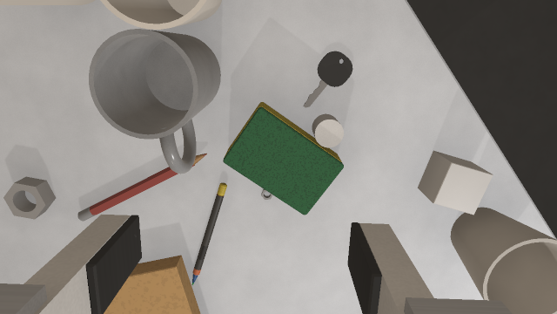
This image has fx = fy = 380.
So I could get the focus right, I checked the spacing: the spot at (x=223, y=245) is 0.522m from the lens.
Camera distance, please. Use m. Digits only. 0.522
